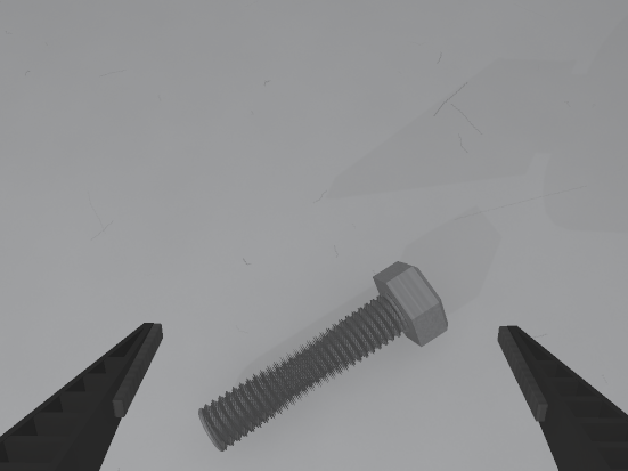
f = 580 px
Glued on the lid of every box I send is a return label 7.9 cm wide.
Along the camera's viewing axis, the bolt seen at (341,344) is 18.8 cm out.
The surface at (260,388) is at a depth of 18.3 cm.
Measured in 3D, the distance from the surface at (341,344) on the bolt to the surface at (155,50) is 15.9 cm.
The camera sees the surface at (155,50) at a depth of 25.9 cm.
